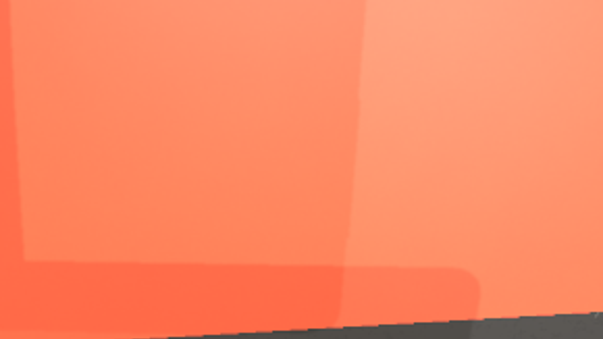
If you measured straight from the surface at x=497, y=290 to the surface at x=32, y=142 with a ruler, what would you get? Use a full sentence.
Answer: As the crow flies, the surface at x=497, y=290 to the surface at x=32, y=142 is 8.2 cm.
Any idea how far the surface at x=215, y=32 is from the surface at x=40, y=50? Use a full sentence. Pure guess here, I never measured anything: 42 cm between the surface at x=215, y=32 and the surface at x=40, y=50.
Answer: The segment joining the surface at x=215, y=32 and the surface at x=40, y=50 has a length of 2.7 cm.
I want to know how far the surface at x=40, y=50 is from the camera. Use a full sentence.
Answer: In camera coordinates, the surface at x=40, y=50 has a depth of 12.1 cm.
